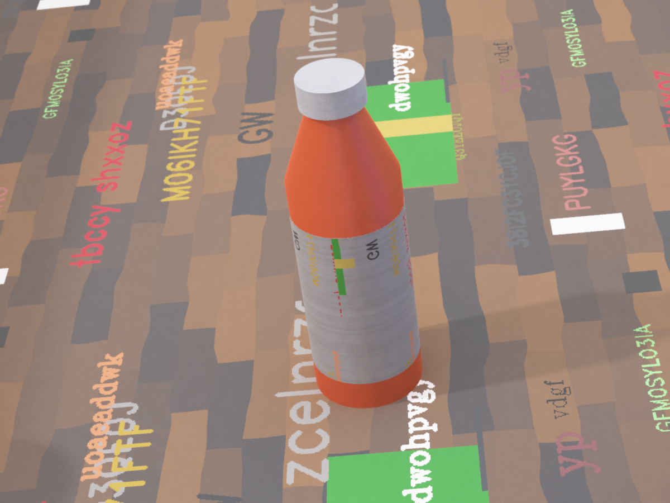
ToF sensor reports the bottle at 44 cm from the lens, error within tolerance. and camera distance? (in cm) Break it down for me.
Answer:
Distance from the camera = 44.0 cm (from the question)
So the depth is 44.0 cm.
